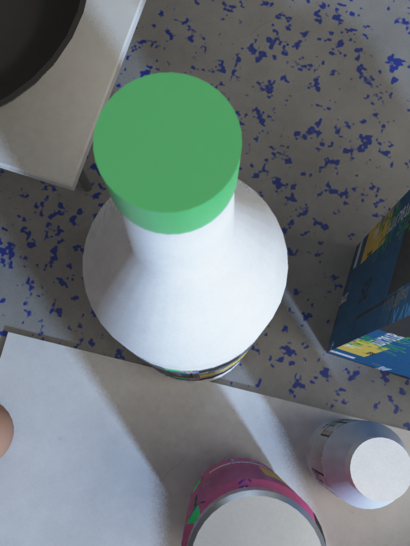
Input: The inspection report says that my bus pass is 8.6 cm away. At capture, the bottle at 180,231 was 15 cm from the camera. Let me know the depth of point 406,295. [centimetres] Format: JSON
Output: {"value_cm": 27.3}
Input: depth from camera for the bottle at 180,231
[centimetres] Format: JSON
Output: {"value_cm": 15}
